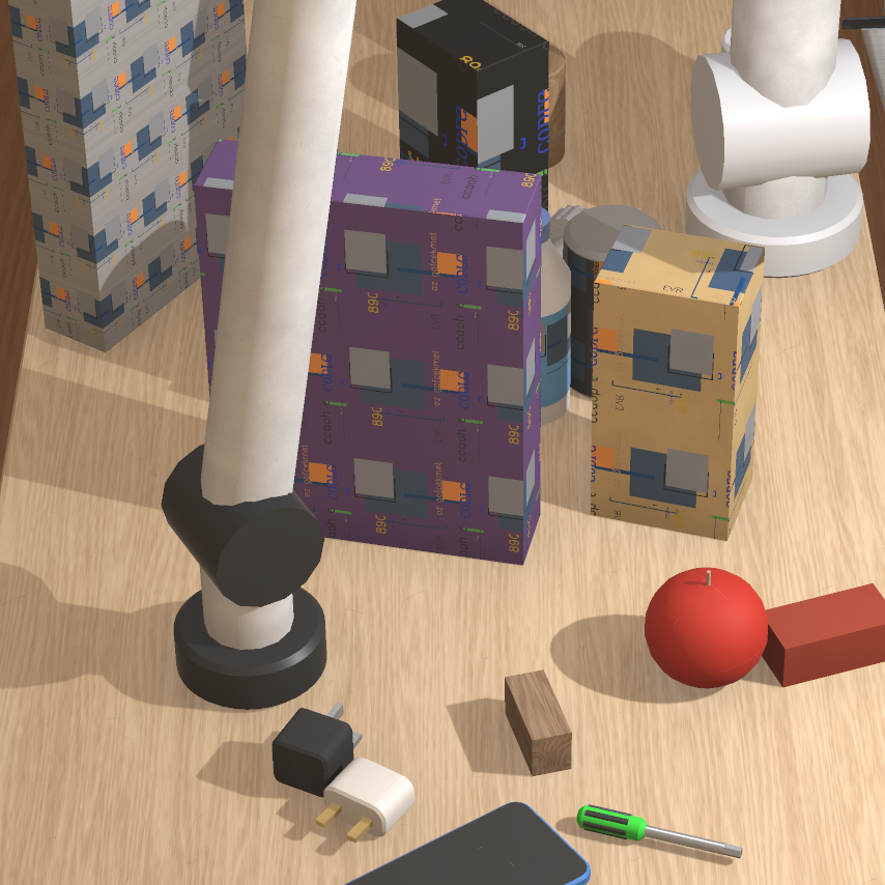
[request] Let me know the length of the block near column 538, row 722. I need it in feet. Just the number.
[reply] 0.2
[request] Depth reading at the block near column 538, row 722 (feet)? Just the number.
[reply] 6.3
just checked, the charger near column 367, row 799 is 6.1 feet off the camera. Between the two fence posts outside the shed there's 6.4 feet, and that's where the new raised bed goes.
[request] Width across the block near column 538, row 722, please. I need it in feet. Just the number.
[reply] 0.1
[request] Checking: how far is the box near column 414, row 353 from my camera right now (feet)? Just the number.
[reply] 6.5
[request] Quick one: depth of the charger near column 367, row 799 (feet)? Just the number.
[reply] 6.1
